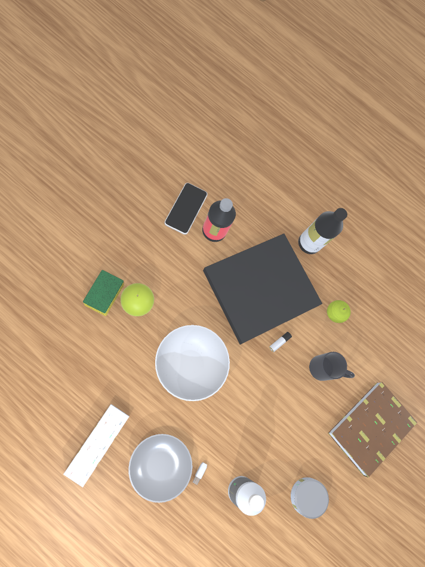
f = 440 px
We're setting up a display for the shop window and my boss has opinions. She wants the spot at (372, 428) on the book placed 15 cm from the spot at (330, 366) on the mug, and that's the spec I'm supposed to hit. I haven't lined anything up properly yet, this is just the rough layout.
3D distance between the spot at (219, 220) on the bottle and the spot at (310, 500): 70 cm.
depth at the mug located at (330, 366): 115 cm.
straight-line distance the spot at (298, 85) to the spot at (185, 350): 92 cm.
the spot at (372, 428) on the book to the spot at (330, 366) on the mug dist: 18 cm.
